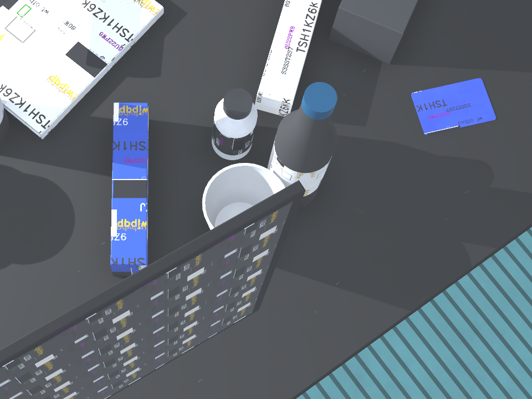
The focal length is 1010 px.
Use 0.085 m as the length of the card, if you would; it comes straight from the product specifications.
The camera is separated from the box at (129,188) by 1.071 m.
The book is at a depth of 1.157 m.
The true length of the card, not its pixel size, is 0.085 m.
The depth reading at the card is 1.154 m.
